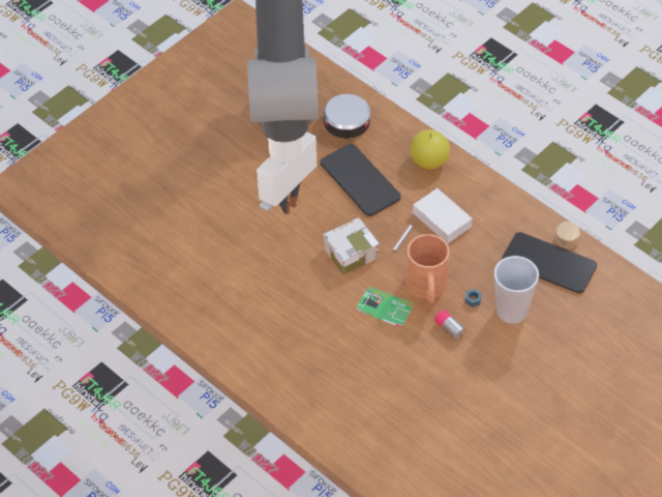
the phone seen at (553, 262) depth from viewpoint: 3 m.
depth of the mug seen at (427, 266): 2.9 m.
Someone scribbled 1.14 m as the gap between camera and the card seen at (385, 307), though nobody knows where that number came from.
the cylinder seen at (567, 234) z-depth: 3.02 m.
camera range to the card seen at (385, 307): 2.96 m.
